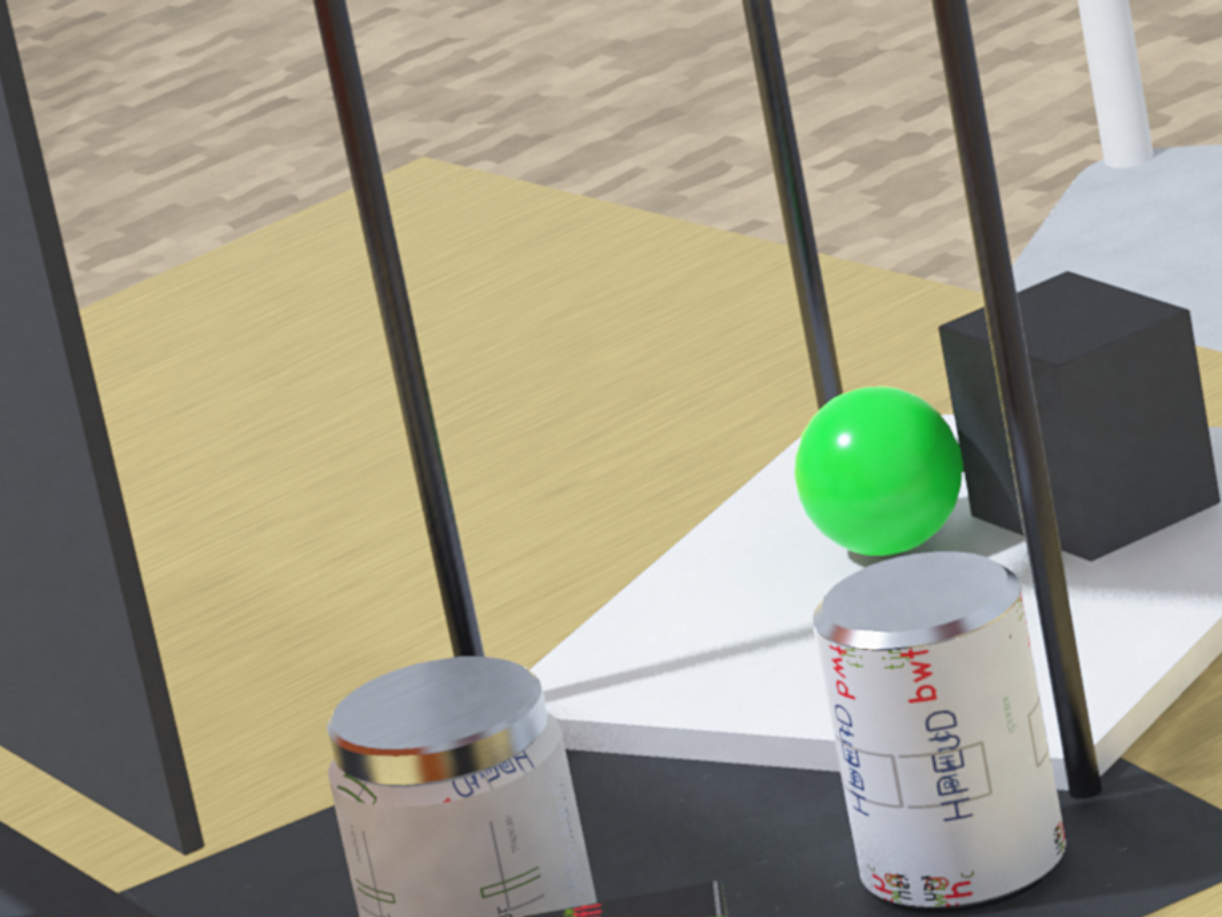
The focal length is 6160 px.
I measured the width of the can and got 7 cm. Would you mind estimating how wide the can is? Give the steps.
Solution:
Physical size = 7.0 cm (your figure)
No estimate is needed, so the answer is 7.0 cm.
